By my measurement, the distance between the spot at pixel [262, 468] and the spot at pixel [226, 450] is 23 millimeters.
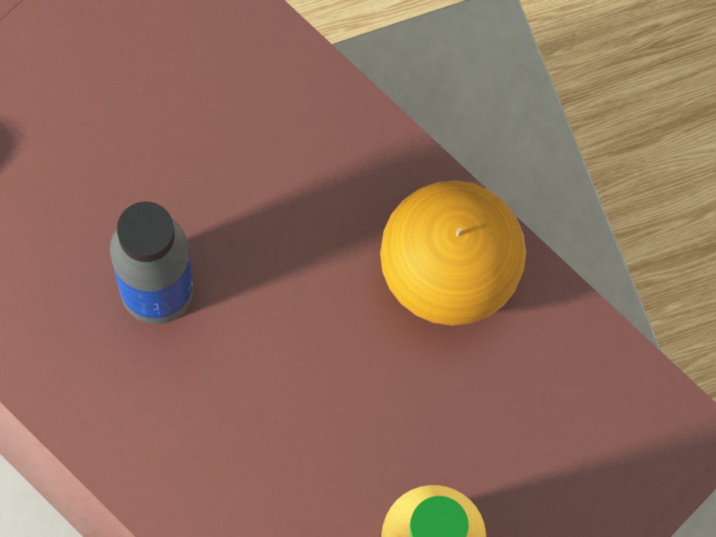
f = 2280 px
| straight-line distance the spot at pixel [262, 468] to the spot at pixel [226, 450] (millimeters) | 23 |
